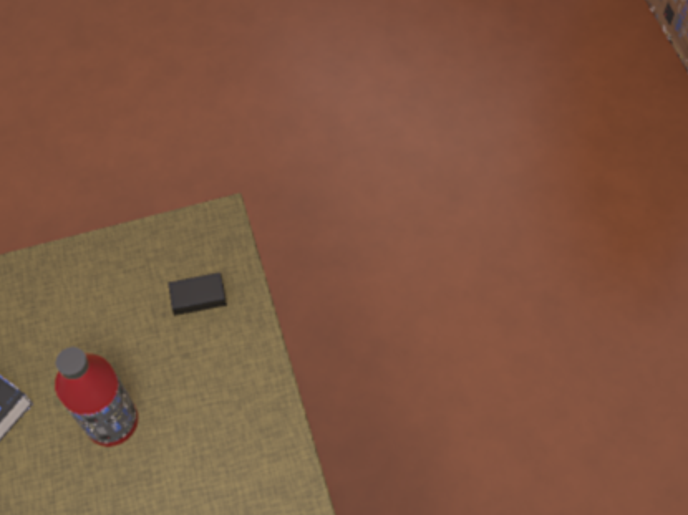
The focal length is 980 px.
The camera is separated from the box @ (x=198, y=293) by 1194 millimetres.
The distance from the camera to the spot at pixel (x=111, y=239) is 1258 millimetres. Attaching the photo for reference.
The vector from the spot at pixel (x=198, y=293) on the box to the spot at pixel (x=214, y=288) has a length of 21 millimetres.
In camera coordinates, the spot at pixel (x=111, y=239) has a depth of 1258 millimetres.
